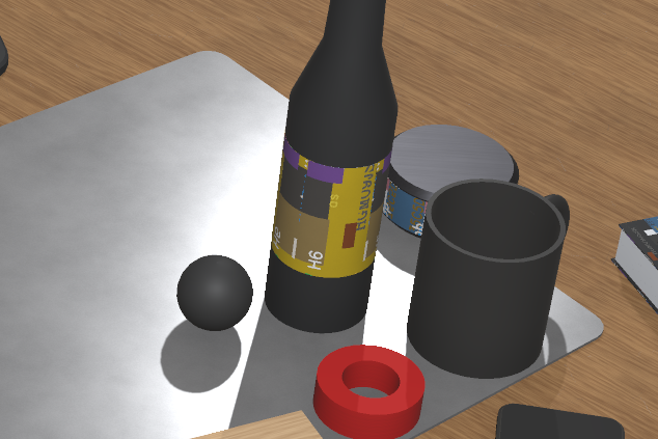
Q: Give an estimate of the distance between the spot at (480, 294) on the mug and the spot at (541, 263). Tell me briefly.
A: Straight line: 0.04 meters.
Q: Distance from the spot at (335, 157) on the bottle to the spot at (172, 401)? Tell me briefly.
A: Just about 0.16 meters.
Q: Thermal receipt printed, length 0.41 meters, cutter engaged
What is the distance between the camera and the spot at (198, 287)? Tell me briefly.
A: Roughly 1.43 meters from the viewpoint.
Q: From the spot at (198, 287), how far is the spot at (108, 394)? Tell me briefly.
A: Approximately 0.08 meters.
